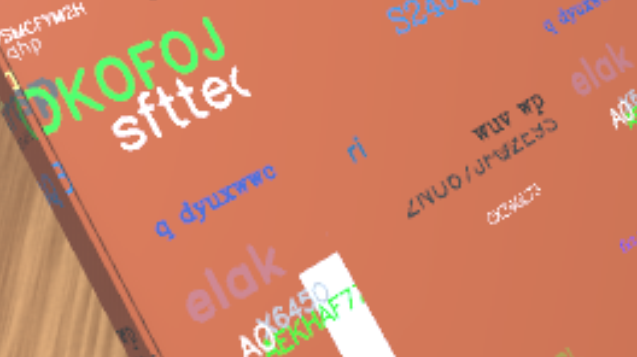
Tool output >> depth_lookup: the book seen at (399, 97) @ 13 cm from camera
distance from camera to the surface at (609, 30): 15 cm.
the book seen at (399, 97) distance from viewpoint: 13 cm.
